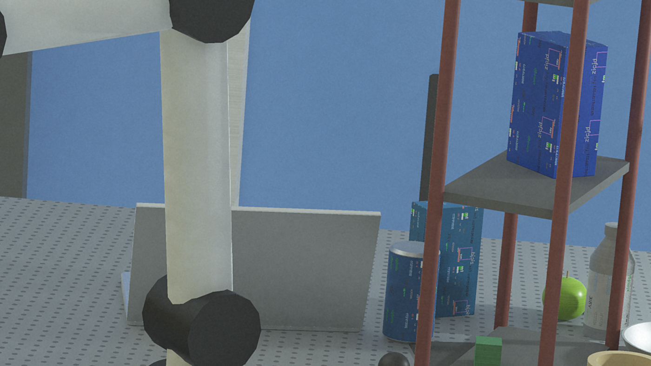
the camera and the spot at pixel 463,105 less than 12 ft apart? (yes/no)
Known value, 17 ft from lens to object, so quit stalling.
no
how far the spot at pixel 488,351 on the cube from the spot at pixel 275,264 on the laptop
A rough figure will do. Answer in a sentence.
The vector from the spot at pixel 488,351 on the cube to the spot at pixel 275,264 on the laptop has a length of 1 ft.
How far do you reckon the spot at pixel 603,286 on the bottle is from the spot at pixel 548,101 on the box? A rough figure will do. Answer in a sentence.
The straight-line distance between the spot at pixel 603,286 on the bottle and the spot at pixel 548,101 on the box is 1 ft.
